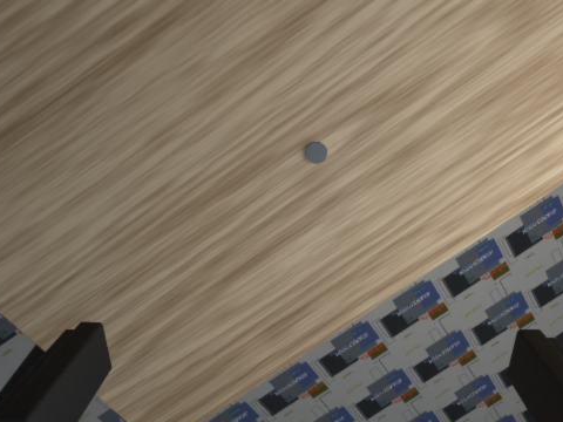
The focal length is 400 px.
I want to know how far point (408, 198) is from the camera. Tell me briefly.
Roughly 0.35 m.

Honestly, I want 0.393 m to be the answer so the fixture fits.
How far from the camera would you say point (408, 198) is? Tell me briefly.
Looks like 0.35 m.

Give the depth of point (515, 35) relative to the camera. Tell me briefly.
0.316 m.

